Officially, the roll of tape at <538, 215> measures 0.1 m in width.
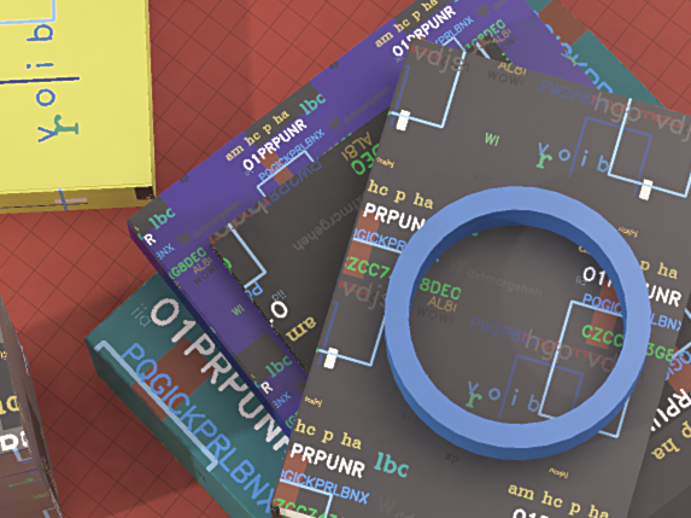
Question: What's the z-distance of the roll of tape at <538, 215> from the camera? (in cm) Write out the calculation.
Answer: Physical size = 10.0 cm, as given
Edges: (385, 322), (650, 322)
Size in the image = 650 - 385 = 265 px
Focal length ≈ 4490 px
Distance = focal length * physical size / size in the image = 4490 * 10.0 / 265 = 169.4 cm
